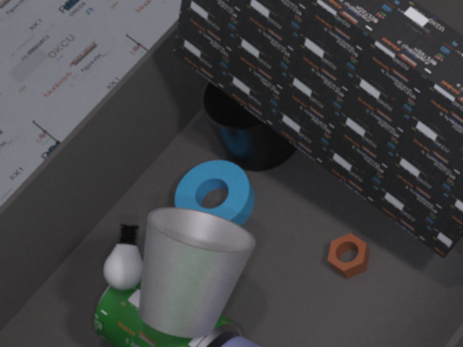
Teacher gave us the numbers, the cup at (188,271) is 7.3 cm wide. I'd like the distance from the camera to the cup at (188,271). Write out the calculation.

True span = 7.3 cm, as given
Endpoints: (143, 265), (236, 281)
Span in the image = sqrt((236 - 143)^2 + (281 - 265)^2) = 94 px
Focal length ≈ 1300 px
Depth = focal length * true span / span in the image = 1300 * 7.3 / 94 = 101.0 cm
